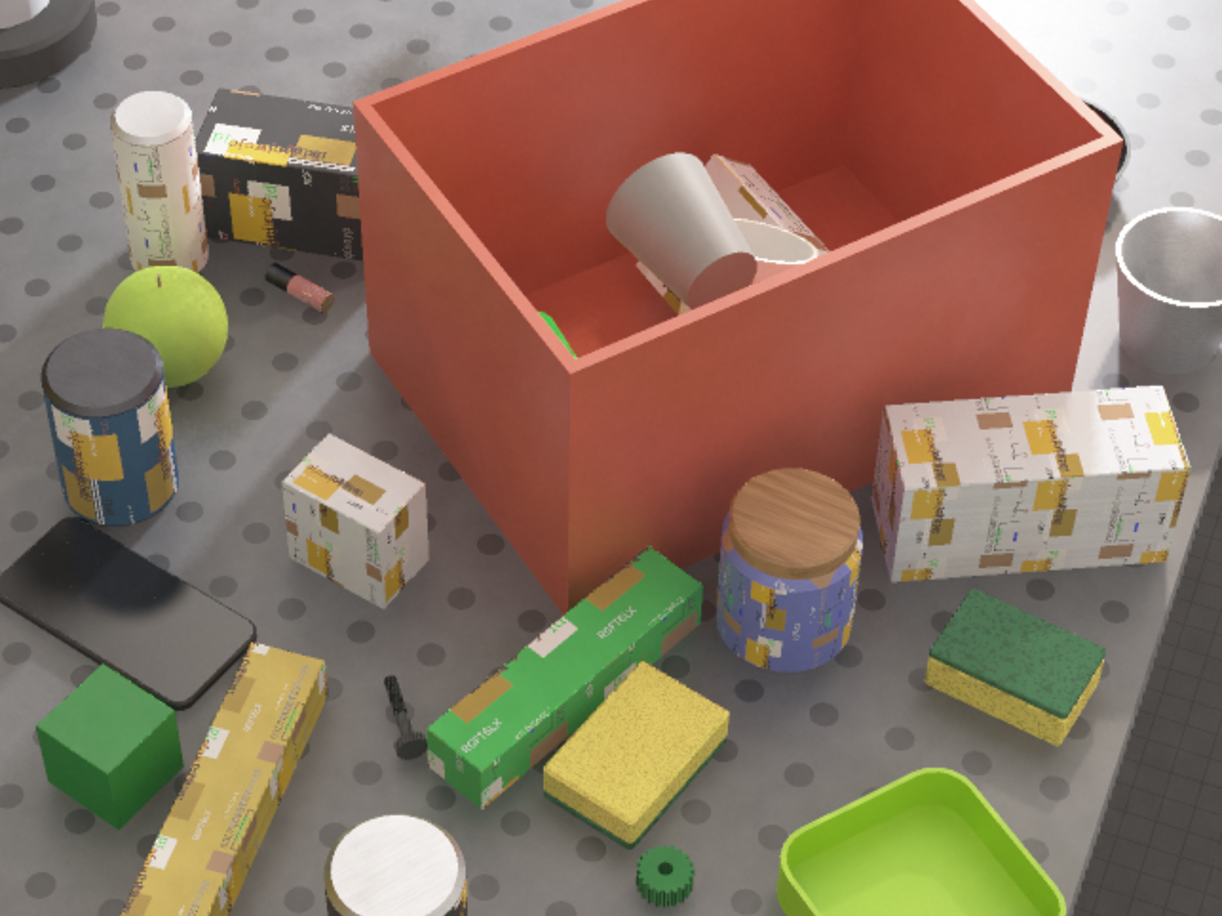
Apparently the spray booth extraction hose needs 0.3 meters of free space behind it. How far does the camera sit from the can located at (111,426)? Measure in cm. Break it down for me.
Actual size ≈ 7.2 cm
Opposite edges: (51, 436), (169, 418)
Size in pixels = √((169 - 51)² + (436 - 418)²) = 119 px
Focal length ≈ 2800 px
Distance = focal length × actual size / size in pixels = 2800 × 7.2 / 119 = 169.4 cm
